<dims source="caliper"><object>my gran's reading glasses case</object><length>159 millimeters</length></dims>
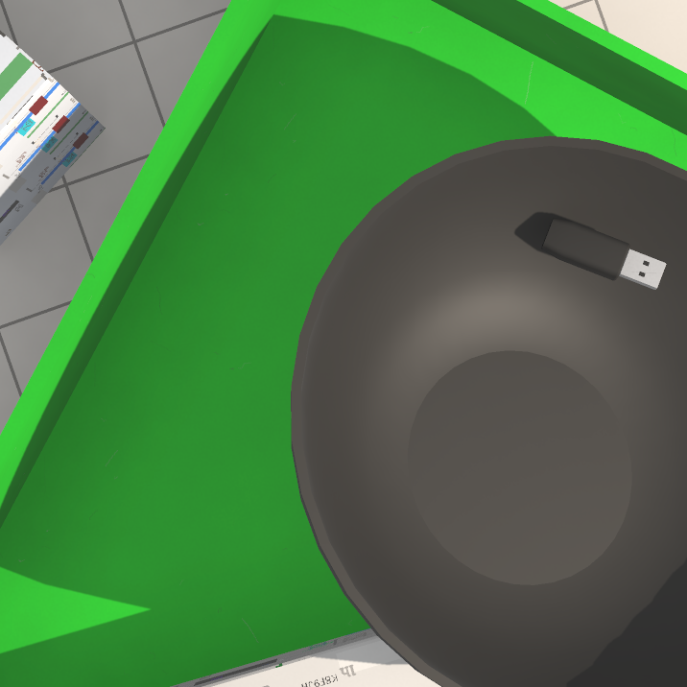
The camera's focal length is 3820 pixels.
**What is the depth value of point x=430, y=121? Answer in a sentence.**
The z-distance from the camera to point x=430, y=121 is 1195 millimeters.

